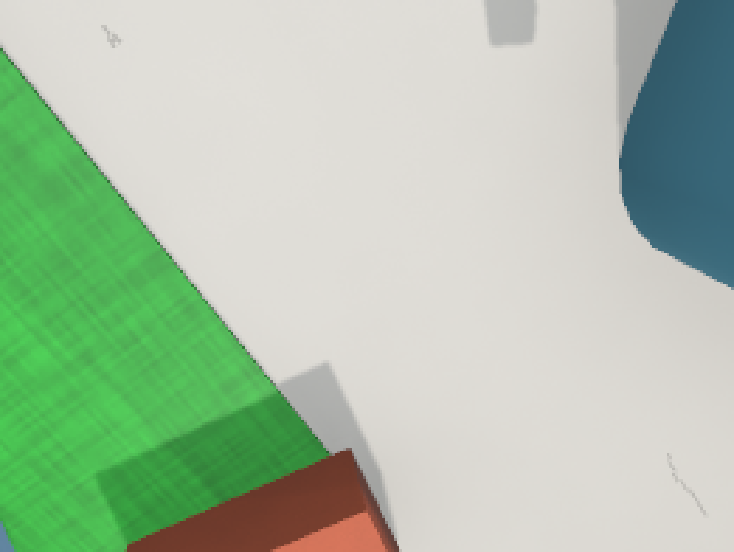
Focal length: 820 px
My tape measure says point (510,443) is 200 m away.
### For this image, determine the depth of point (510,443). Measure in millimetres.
About 202 mm, going by the photo. Is 200 m a typo?

